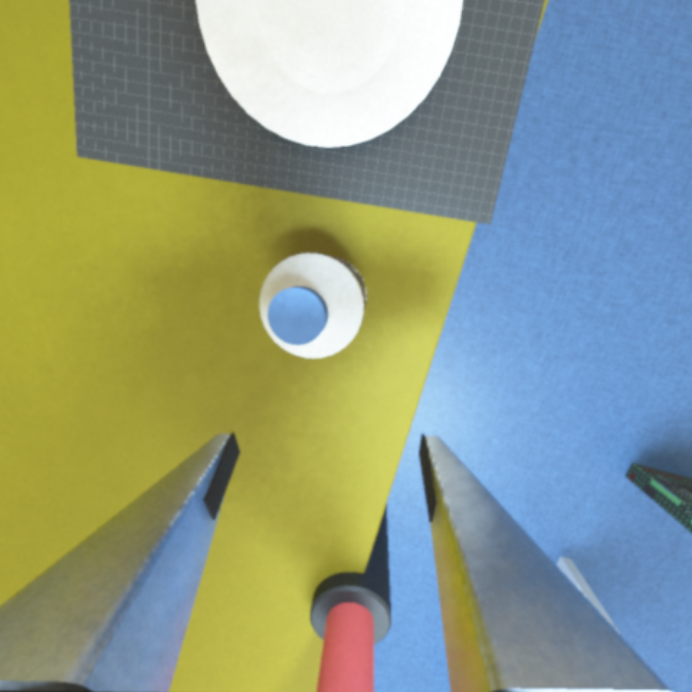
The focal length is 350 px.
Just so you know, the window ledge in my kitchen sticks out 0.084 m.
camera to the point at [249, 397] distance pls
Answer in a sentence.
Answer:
I'd say 0.34 m.
